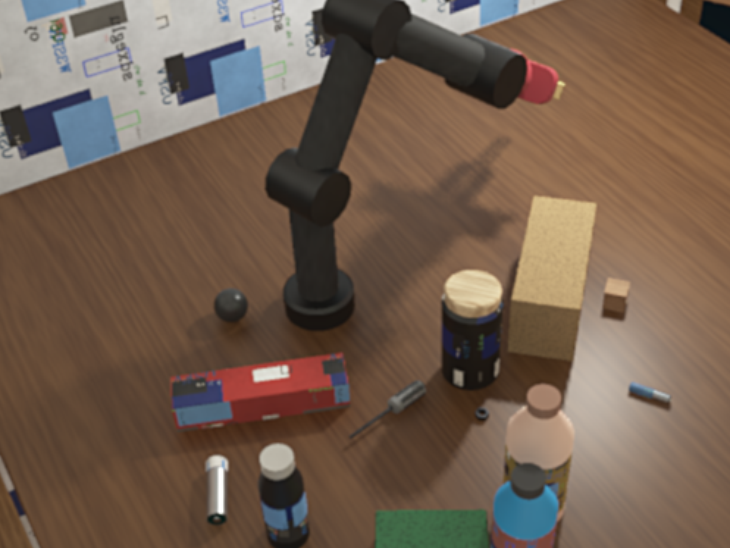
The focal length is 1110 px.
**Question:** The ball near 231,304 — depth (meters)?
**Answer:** 1.267

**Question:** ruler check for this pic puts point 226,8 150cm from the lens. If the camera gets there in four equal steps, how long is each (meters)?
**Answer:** 0.375

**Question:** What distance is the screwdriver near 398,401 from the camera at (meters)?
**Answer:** 1.174

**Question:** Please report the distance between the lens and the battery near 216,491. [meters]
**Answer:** 1.095

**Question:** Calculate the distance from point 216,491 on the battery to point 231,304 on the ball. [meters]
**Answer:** 0.249

